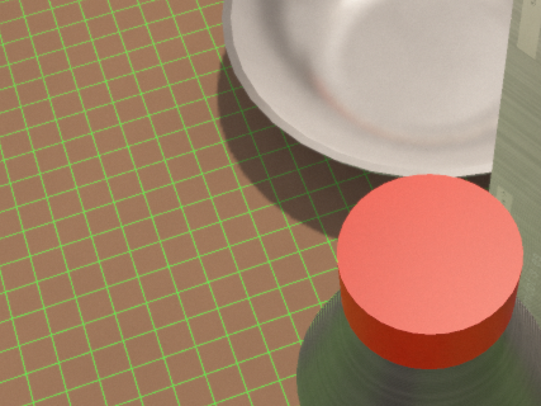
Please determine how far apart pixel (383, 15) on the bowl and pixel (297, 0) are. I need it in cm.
~3.2 centimeters

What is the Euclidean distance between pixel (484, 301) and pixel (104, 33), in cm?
~27.9 centimeters

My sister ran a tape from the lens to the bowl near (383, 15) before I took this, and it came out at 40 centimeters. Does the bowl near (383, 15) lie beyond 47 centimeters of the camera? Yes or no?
no

